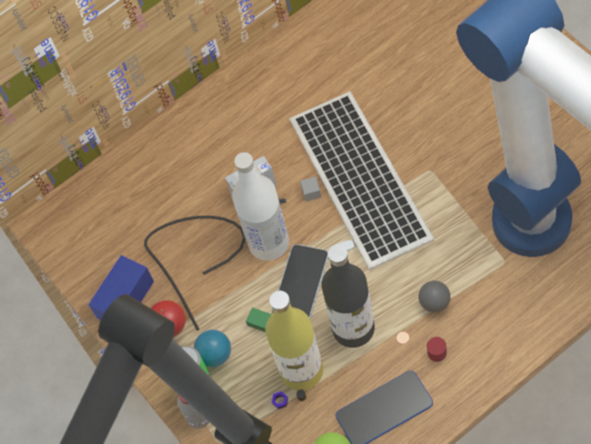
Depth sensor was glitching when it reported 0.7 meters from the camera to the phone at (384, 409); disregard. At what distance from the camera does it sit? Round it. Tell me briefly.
2.3 meters or so.
